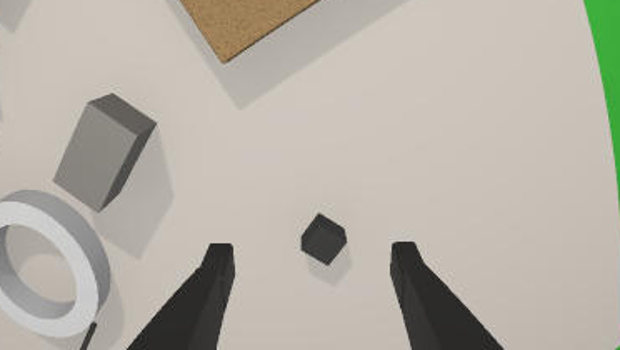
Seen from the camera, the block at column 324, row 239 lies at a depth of 26.1 cm.
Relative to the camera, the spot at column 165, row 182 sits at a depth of 26.9 cm.
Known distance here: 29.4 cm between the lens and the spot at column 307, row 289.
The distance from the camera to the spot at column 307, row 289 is 29.4 cm.
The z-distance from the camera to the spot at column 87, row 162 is 22.8 cm.
